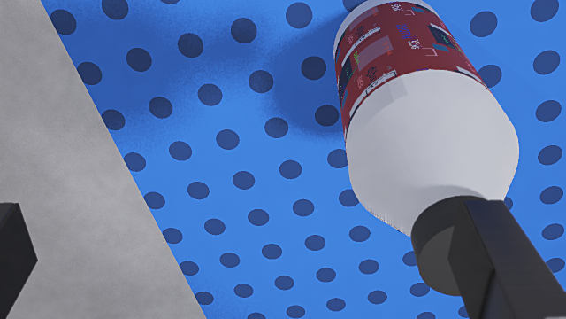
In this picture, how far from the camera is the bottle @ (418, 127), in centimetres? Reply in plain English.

About 18.7 cm.

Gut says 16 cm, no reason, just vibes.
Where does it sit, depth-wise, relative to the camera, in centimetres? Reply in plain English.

Depth: 18.7 cm.

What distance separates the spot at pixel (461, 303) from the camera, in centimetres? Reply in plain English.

41.7 cm or so.

